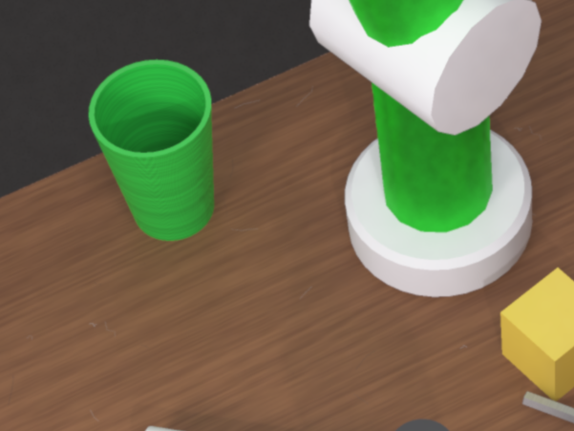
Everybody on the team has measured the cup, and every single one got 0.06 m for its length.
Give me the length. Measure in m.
It's 0.06 m long.
